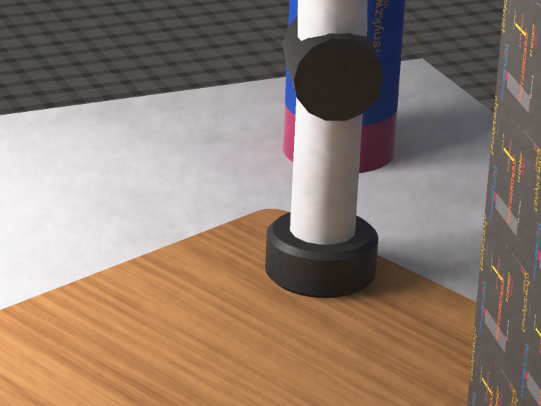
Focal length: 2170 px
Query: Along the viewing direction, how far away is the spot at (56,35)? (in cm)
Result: 409 centimetres.
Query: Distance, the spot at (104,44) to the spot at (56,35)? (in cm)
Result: 10 centimetres.
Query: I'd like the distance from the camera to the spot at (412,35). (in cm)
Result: 416 centimetres.
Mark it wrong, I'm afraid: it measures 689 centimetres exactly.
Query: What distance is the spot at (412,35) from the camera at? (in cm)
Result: 689 centimetres.
